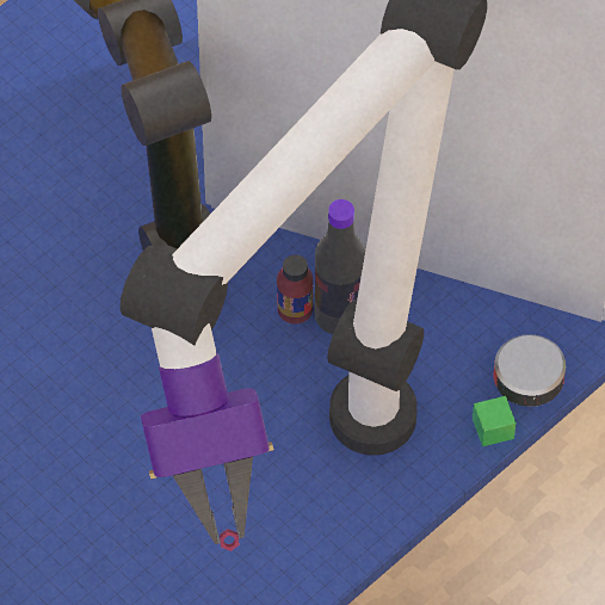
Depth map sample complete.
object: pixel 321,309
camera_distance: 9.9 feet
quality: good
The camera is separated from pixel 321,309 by 9.9 feet.
